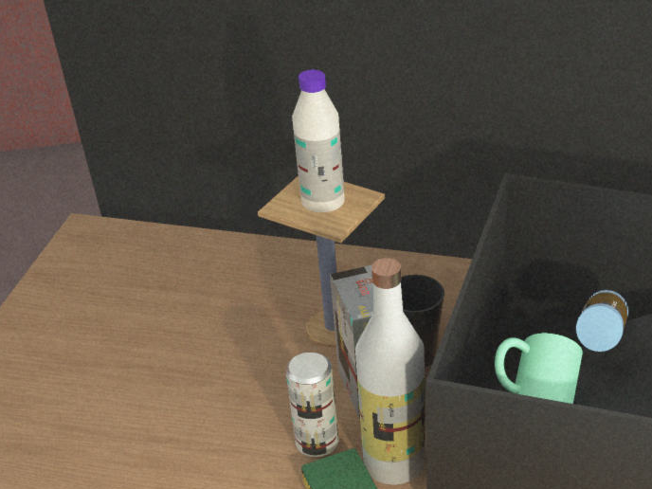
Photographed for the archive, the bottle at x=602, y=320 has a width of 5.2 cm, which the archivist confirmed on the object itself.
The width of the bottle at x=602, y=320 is 5.2 cm.
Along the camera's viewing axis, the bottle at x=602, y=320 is 119.4 cm out.
